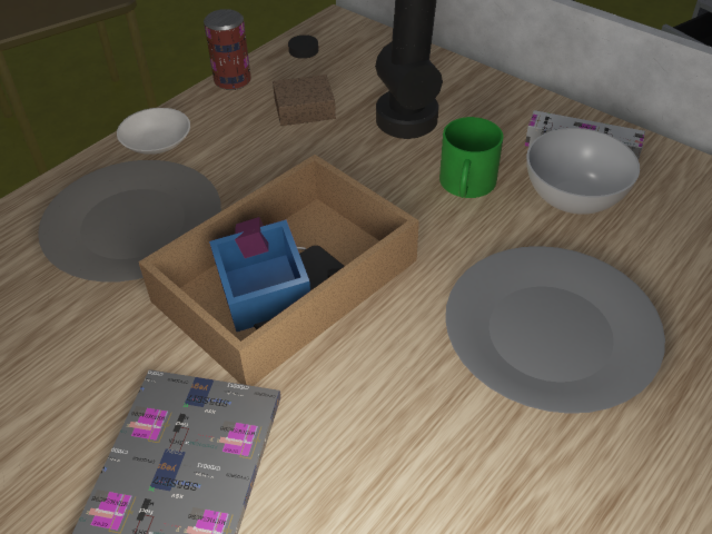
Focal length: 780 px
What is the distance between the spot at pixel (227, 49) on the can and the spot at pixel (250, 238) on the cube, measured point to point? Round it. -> 47 cm.
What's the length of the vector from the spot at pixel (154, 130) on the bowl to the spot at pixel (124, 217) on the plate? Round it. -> 21 cm.
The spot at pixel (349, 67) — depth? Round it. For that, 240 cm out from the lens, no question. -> 240 cm.
